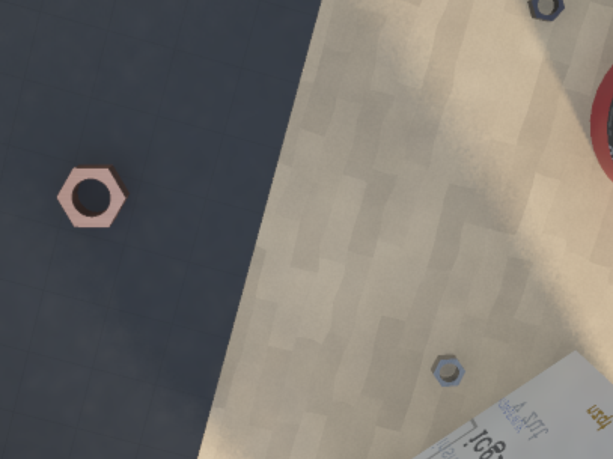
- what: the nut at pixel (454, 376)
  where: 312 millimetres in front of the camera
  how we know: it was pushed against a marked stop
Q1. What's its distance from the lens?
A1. 312 millimetres

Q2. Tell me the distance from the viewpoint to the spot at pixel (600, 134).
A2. approx. 292 millimetres

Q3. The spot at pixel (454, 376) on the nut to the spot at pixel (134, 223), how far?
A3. approx. 121 millimetres

